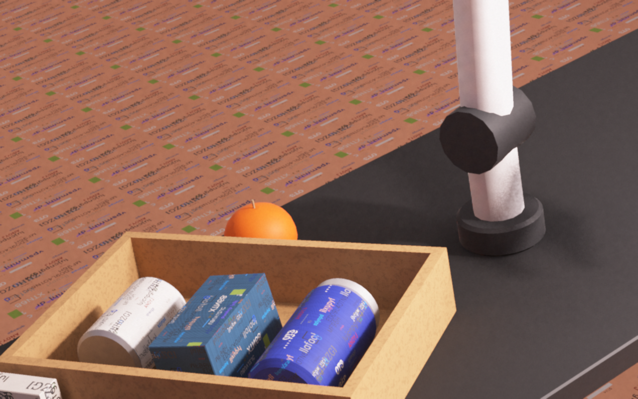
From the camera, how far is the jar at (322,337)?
I'd estimate 1.3 meters.
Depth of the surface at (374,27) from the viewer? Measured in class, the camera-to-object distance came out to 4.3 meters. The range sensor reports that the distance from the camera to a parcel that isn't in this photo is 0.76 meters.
It's 4.3 meters away.
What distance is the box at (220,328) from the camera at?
The depth is 1.4 meters.
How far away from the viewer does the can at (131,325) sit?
Depth: 1.4 meters.
